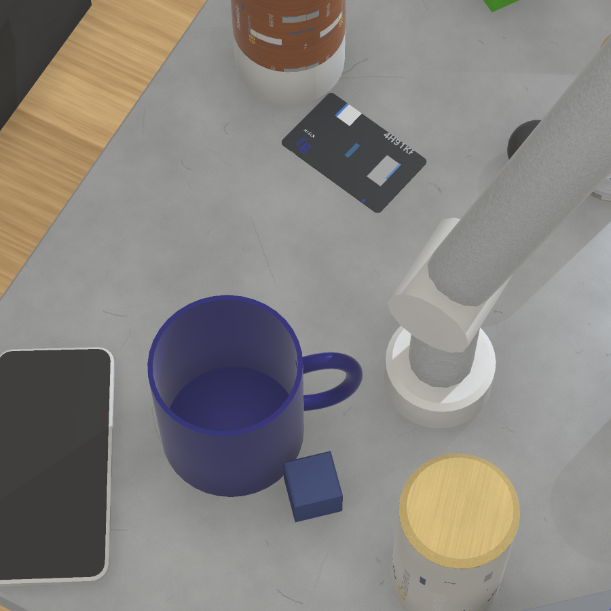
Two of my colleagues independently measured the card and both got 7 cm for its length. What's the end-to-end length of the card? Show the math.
Real size = 7.0 cm (your figure)
So the length is 7.0 cm.
